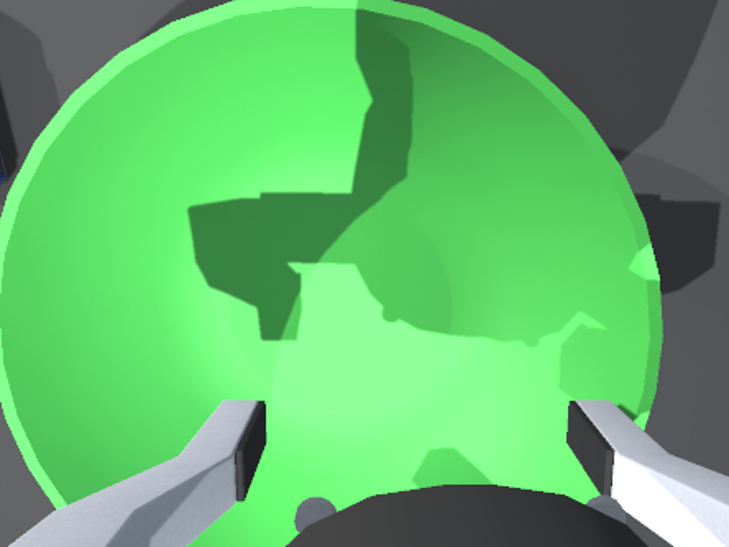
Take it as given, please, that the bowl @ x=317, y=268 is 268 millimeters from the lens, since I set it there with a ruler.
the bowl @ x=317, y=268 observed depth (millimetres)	268
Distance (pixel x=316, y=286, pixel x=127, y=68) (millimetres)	109
